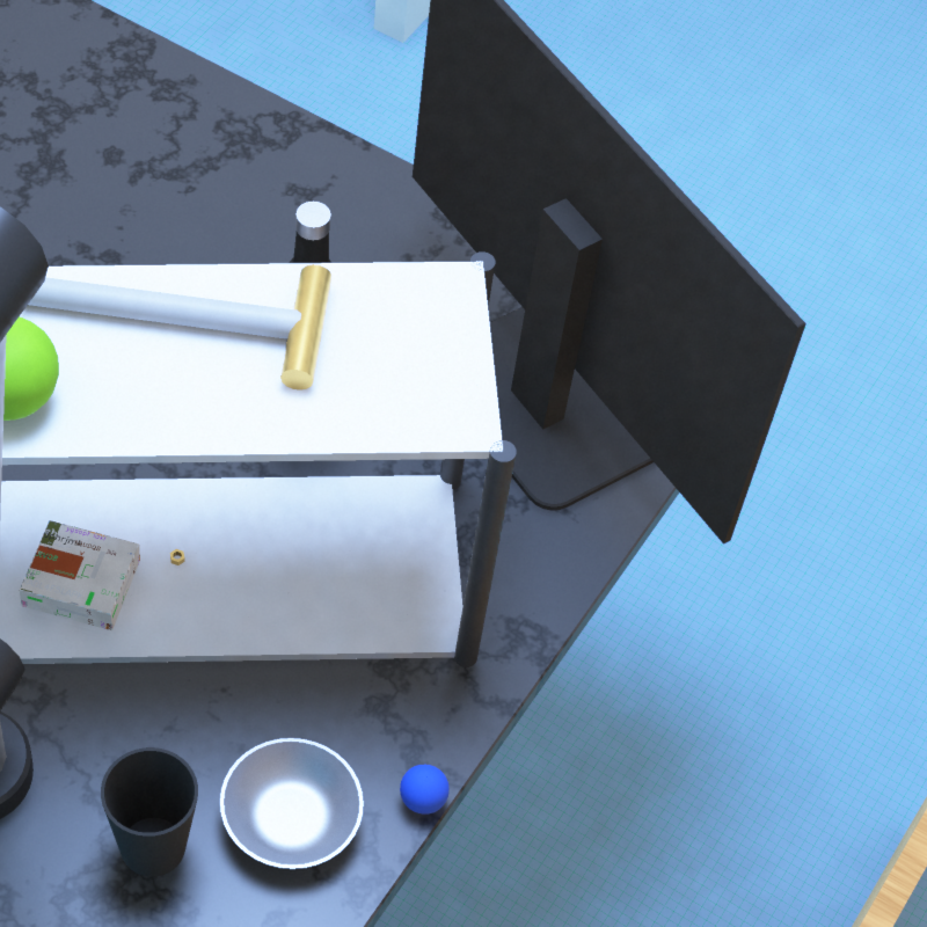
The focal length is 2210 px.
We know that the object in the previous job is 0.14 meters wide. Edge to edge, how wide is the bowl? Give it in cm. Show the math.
Depth ≈ 191.5 cm
Edge pixels: (220, 803), (362, 803)
Apparent size = 362 - 220 = 142 px
True size = depth · apparent size / focal length = 191.5 · 142 / 2210 = 12.3 cm
